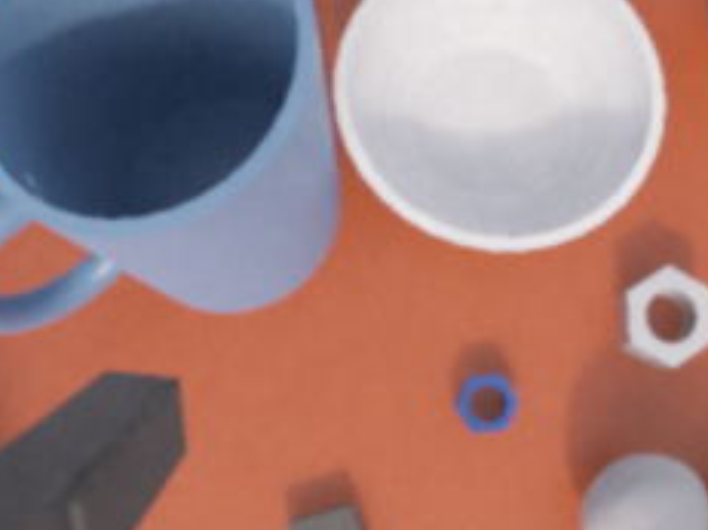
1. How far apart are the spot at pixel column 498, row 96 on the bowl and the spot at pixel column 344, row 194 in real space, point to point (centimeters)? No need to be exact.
roughly 6 centimetres
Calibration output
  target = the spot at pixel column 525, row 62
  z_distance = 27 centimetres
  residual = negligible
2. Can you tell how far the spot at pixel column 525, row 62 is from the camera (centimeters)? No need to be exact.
It's 27 centimetres.
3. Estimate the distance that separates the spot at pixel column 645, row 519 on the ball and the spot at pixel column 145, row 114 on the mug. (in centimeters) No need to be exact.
Straight line: 18 centimetres.
